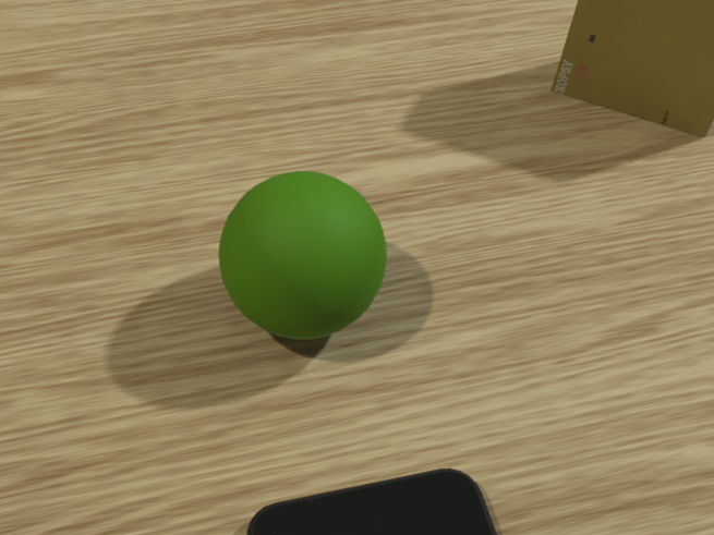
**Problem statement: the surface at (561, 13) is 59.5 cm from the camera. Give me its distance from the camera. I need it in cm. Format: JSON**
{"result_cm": 59.5}

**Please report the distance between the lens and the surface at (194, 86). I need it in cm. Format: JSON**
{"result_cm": 52.5}

